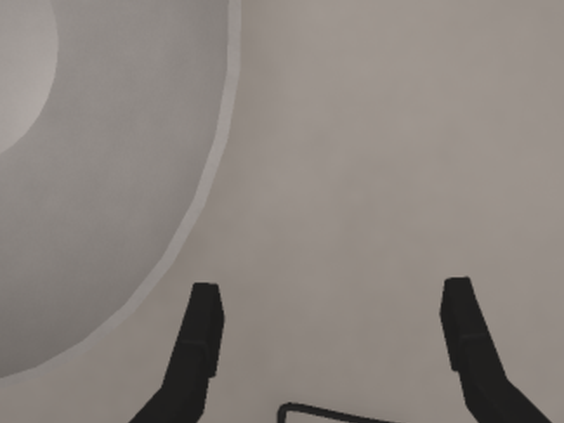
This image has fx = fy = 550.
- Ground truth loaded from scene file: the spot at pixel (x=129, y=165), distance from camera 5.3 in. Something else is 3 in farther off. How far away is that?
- 8.3 in.
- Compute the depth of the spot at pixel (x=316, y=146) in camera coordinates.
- Roughly 6.3 in.
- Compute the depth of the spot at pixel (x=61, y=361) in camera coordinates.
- Roughly 4.5 in.
